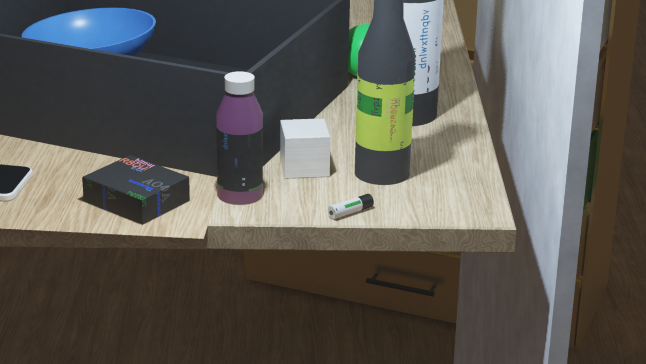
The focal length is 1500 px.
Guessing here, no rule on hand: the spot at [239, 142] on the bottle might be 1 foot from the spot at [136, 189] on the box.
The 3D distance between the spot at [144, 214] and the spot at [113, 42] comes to 1.2 feet.
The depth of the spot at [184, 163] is 5.3 feet.
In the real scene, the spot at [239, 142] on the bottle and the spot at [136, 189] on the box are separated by 0.4 feet, point to point.
